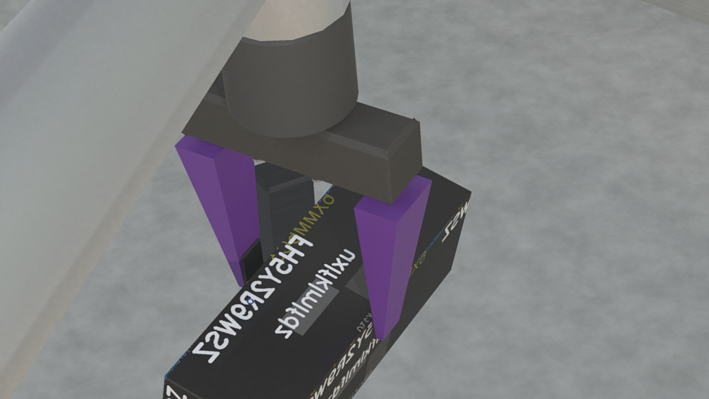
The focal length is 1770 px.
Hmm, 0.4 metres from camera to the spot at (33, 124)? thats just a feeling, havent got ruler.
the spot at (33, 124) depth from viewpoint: 0.475 metres
